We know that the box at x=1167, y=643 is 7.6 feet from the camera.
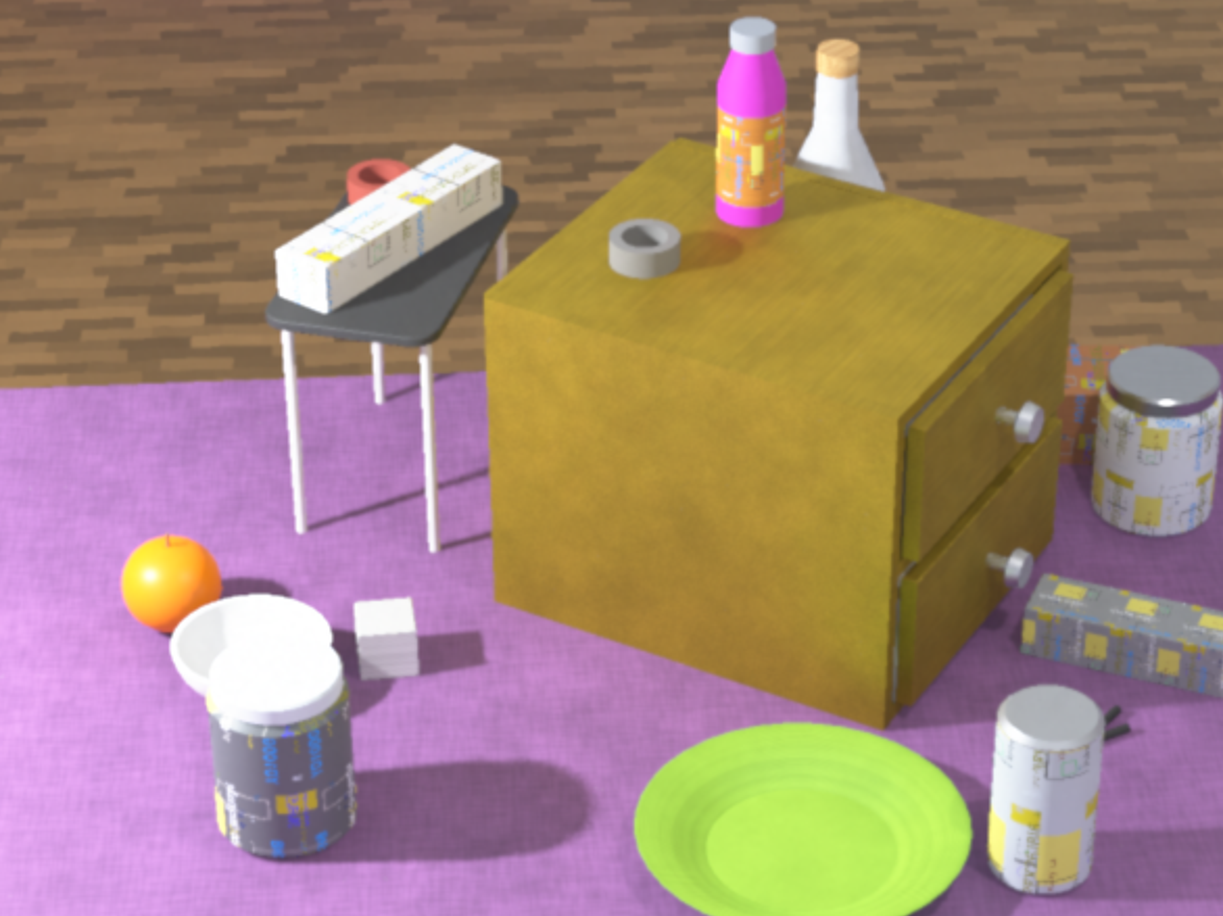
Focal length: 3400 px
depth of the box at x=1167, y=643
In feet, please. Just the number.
7.6
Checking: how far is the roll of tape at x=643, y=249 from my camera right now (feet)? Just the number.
7.5
